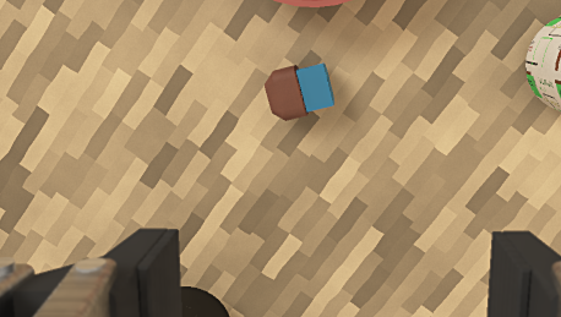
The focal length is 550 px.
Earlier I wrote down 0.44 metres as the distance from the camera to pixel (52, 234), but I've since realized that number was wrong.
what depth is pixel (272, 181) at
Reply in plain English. Roughly 0.325 metres from the viewpoint.
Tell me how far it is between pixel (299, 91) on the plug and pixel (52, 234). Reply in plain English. 0.176 metres
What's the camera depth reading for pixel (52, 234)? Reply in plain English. The camera is 0.353 metres from pixel (52, 234).
